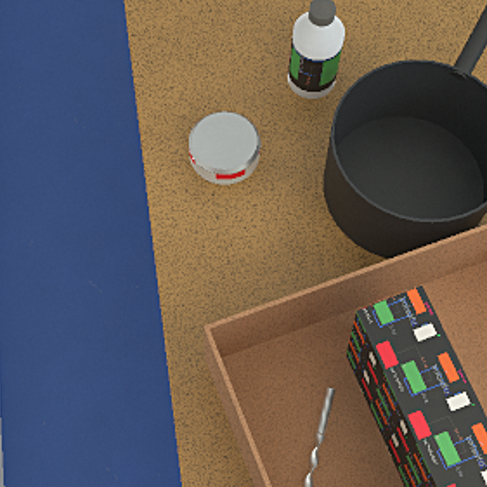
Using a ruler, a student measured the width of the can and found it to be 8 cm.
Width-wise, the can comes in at 8 cm.
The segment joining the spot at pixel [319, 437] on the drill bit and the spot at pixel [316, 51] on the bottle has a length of 43 cm.
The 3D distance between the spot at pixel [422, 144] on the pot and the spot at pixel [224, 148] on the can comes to 24 cm.
